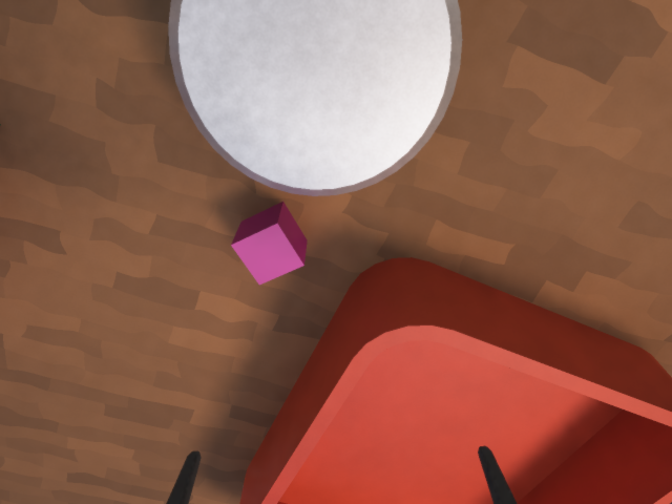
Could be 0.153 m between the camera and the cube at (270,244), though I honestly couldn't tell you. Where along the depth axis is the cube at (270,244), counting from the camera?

Approximately 0.171 m.

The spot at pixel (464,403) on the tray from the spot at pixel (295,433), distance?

Approximately 0.098 m.

